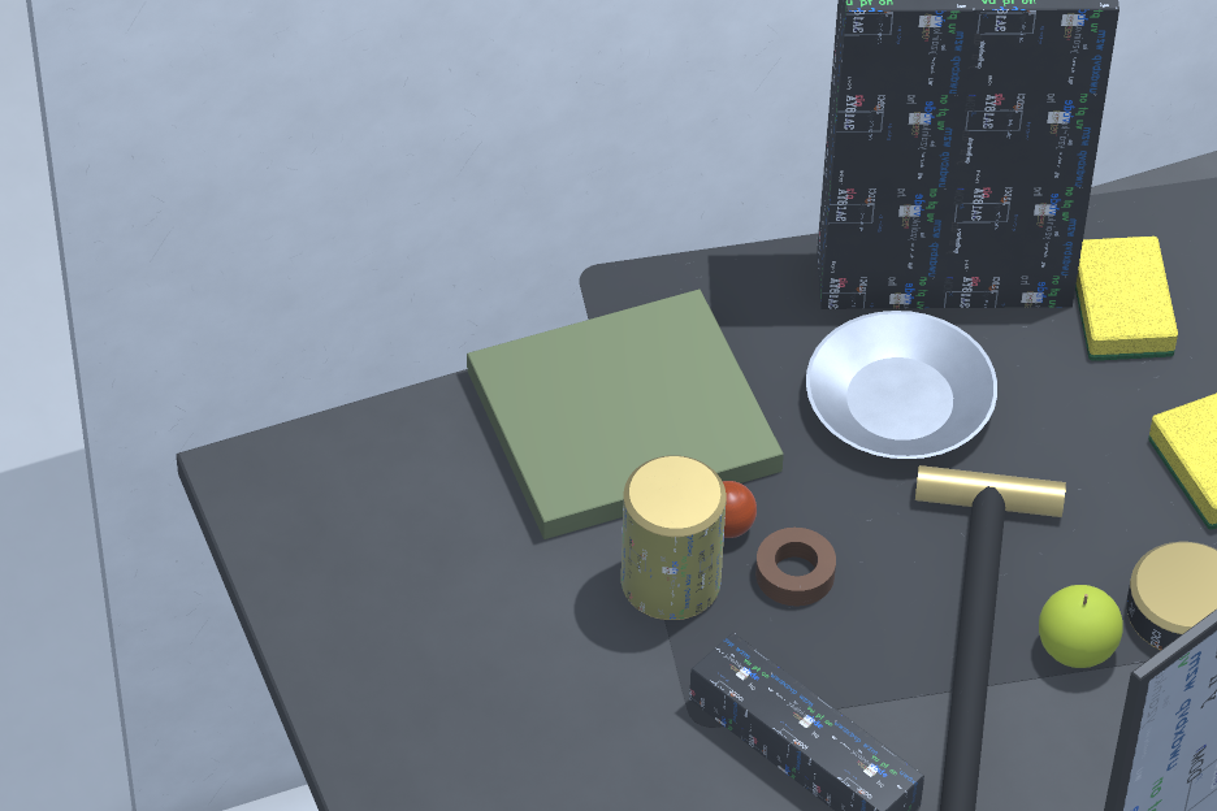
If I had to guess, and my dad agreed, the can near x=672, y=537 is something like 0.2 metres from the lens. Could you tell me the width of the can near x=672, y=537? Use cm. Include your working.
Depth ~ 307.7 cm
Opposite edges: (623, 535), (723, 539)
Span in pixels = sqrt((723 - 623)**2 + (539 - 535)**2) = 100 px
Focal length ~ 4270 px
Physical span = depth * span in pixels / focal length = 307.7 * 100 / 4270 = 7.2 cm
